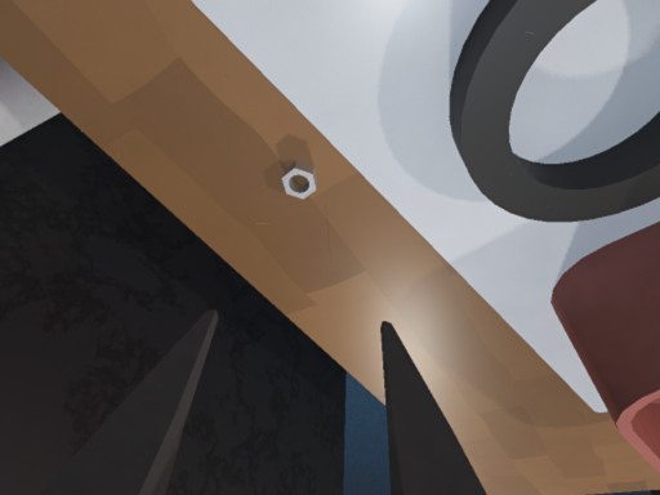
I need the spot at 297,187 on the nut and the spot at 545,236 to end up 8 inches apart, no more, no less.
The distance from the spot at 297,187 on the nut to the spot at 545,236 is 6 inches.
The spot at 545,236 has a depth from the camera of 8 inches.
